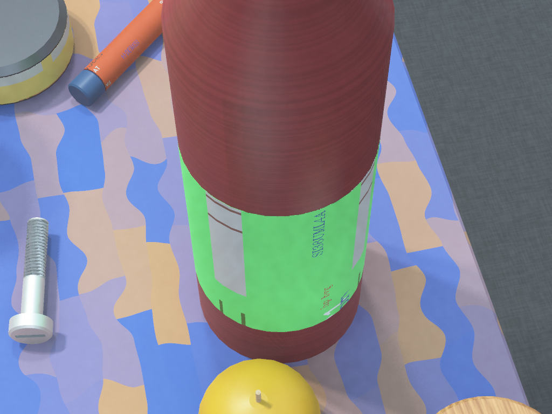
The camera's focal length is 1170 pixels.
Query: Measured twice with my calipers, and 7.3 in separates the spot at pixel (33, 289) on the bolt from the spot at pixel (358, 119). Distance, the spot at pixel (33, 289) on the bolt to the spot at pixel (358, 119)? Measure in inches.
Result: 7.3 in.
